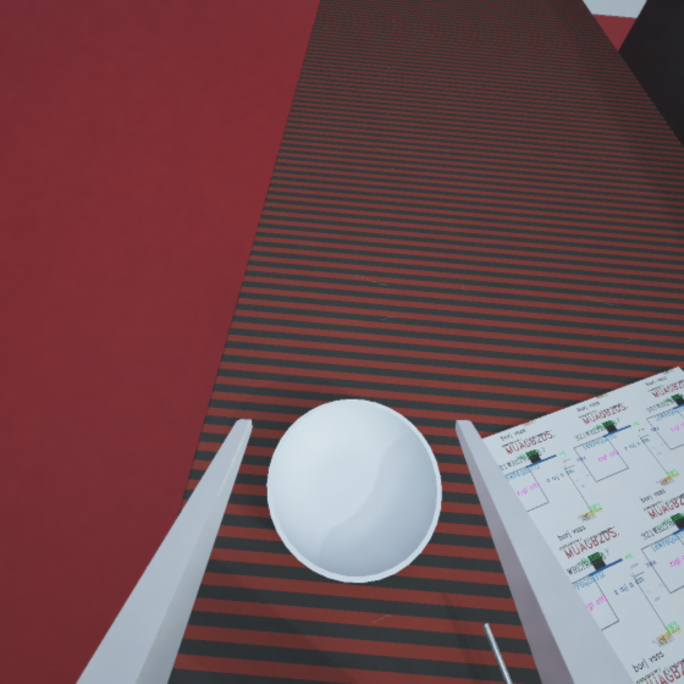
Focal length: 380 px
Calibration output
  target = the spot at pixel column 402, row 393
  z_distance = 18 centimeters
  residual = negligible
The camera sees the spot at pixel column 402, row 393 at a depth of 18 centimeters.
